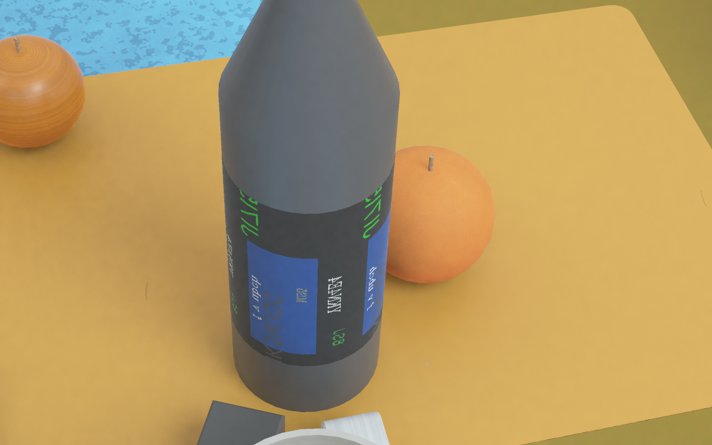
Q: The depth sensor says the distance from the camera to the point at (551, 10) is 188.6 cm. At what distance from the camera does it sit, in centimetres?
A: 188.6 cm
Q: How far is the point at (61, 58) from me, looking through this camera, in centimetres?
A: 61 cm
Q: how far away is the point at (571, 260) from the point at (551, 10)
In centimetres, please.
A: 133.9 cm
